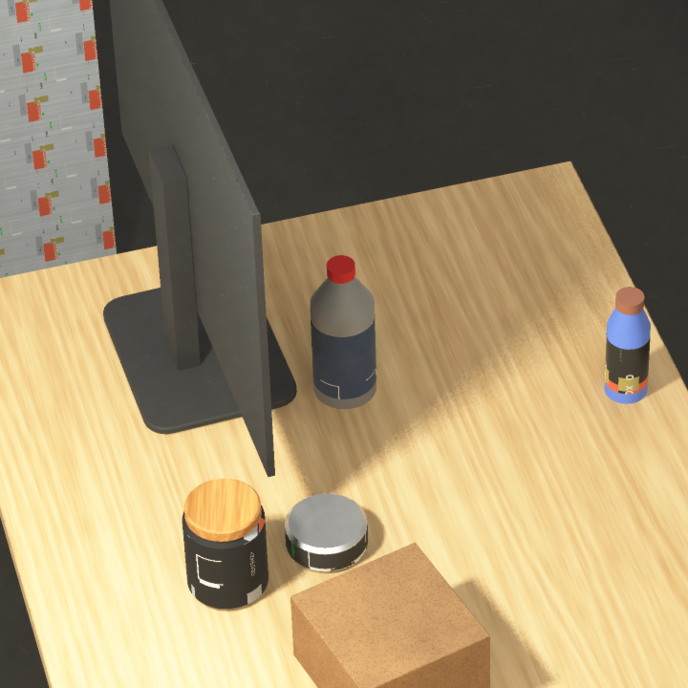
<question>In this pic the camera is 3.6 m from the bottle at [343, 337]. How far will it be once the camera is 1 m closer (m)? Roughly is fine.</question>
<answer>2.6 m</answer>
